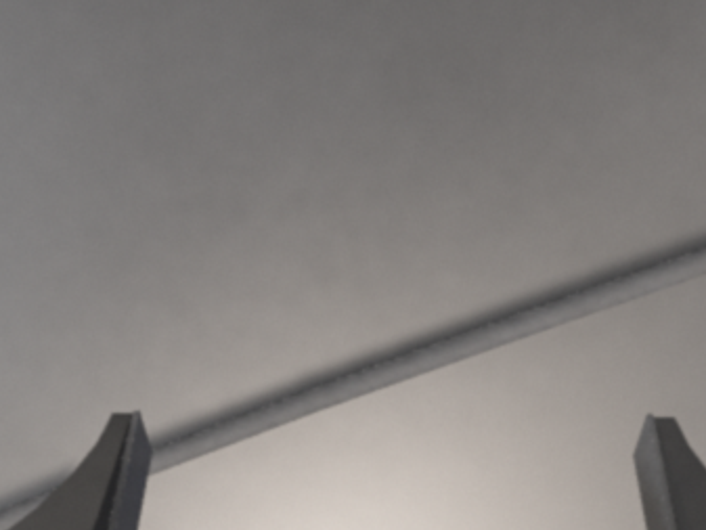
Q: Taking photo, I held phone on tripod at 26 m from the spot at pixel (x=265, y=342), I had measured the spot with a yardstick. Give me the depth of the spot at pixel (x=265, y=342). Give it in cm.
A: Roughly 26.2 centimetres. The 26 m figure must have the wrong number or unit.
